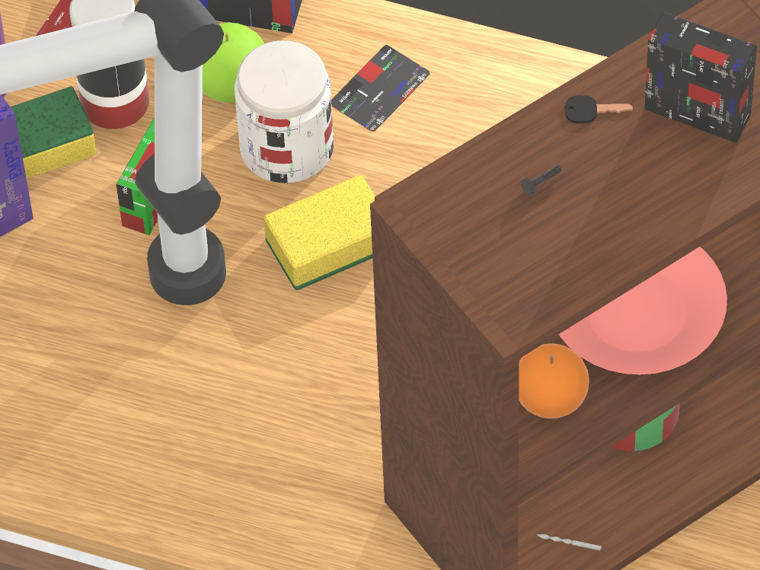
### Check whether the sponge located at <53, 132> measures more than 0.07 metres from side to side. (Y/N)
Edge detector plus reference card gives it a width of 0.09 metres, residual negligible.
Y.

